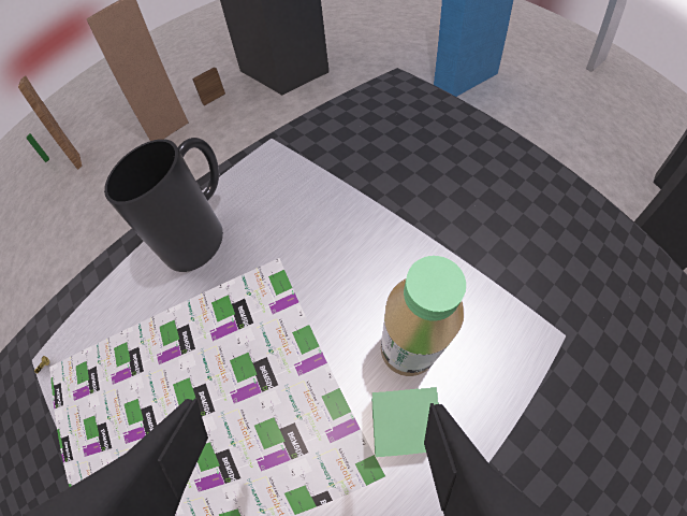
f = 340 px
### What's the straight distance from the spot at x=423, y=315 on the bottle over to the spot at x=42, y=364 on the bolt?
Around 39.5 cm

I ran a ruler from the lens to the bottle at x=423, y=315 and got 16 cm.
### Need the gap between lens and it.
16 cm

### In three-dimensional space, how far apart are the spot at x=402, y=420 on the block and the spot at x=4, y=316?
Around 219.2 cm

